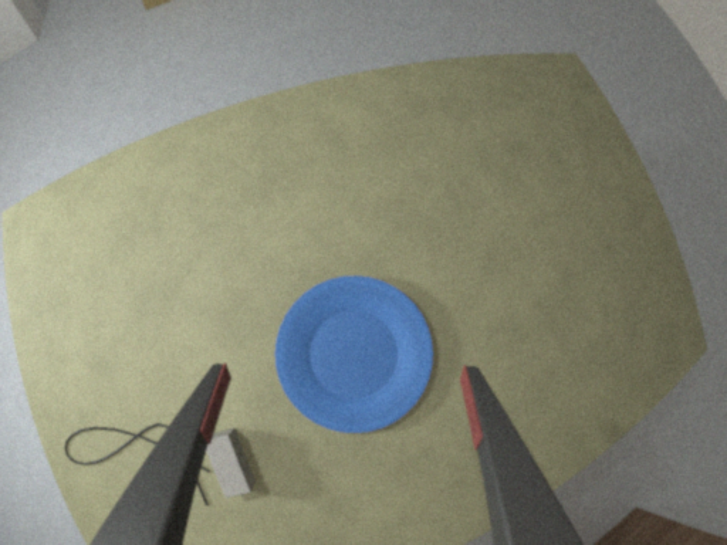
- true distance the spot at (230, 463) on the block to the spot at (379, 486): 180 mm.
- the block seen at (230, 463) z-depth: 345 mm.
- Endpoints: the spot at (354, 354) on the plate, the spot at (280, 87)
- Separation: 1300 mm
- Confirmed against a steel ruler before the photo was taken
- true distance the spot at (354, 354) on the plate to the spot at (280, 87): 1300 mm.
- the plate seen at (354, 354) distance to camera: 437 mm.
